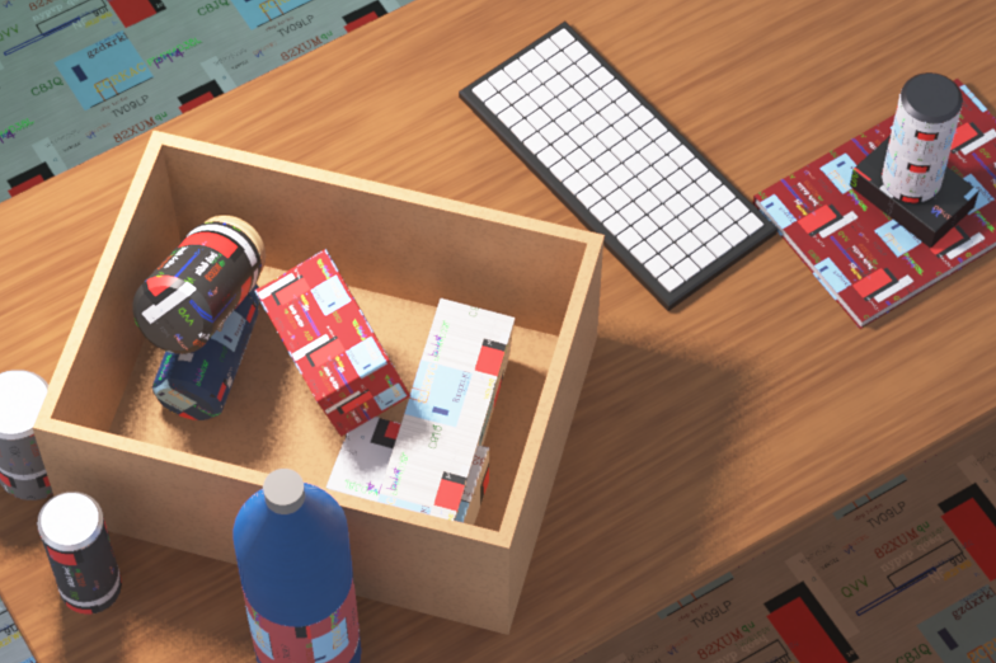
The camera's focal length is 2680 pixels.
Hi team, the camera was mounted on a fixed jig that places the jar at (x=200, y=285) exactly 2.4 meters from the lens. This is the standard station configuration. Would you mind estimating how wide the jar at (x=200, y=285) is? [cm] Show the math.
Depth ≈ 240.0 cm, as given
Endpoints: (169, 256), (230, 311)
Size in the image = √((230 - 169)² + (311 - 256)²) = 82 px
True size = depth · size in the image / focal length = 240.0 · 82 / 2680 = 7.3 cm
